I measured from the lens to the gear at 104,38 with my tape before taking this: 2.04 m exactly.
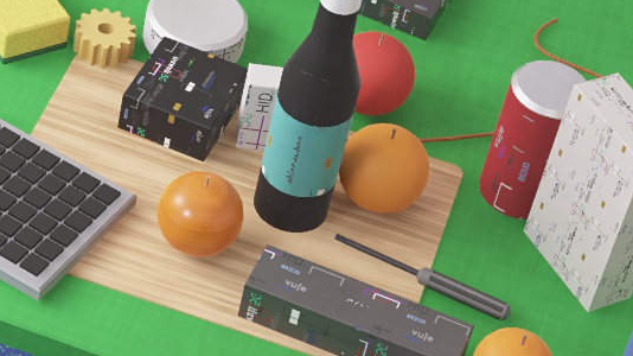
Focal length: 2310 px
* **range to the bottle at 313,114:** 1.85 m
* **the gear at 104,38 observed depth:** 2.04 m
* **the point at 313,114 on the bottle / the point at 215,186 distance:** 0.1 m
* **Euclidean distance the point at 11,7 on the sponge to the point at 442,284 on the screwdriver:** 0.46 m
